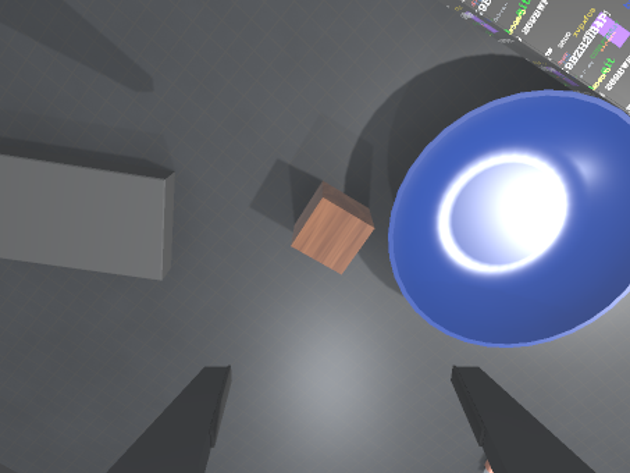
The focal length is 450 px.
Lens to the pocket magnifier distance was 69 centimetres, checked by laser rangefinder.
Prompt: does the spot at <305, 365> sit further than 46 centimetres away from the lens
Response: No.

